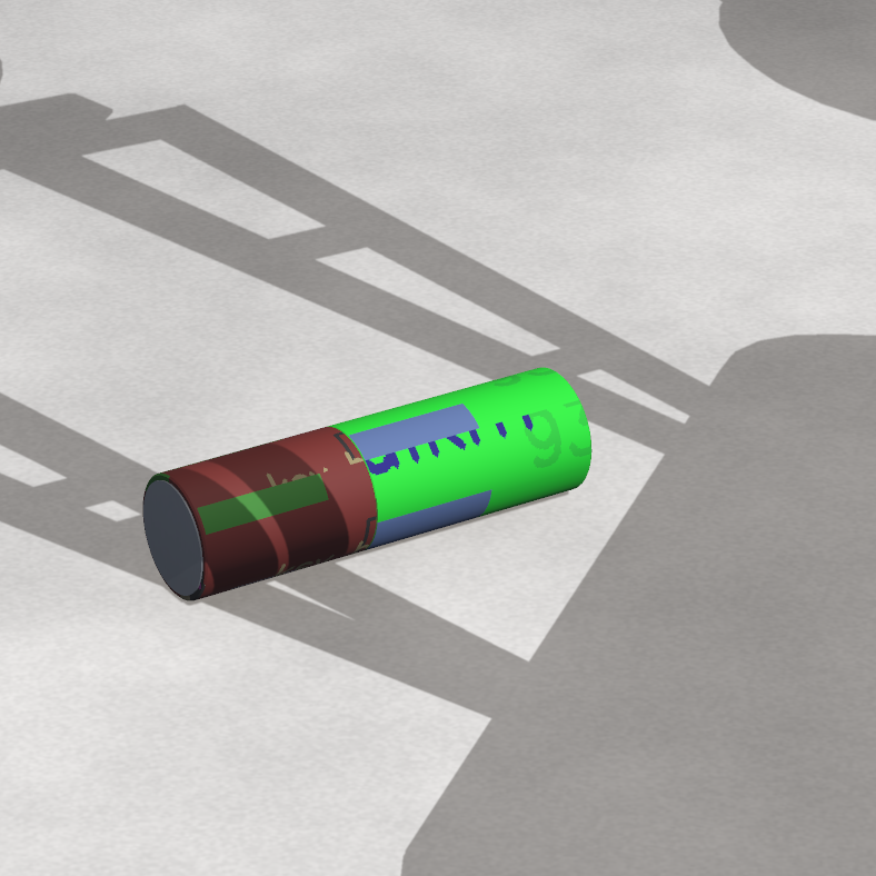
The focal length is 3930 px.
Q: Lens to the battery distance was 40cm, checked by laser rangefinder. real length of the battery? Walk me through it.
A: Distance: about 40.0 cm (from the question)
Endpoints: (148, 544), (586, 419)
Apparent span = sqrt((586 - 148)^2 + (544 - 419)^2) = 455 px
True span = distance * apparent span / focal length = 40.0 * 455 / 3930 = 4.6 cm
